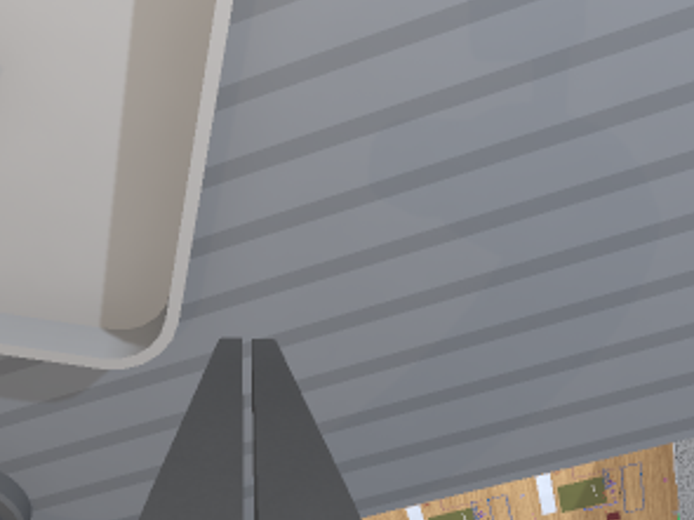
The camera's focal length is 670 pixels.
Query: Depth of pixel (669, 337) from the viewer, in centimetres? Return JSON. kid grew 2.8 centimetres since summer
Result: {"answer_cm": 48.9}
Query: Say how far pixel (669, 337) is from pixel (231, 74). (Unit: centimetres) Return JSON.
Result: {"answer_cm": 33.9}
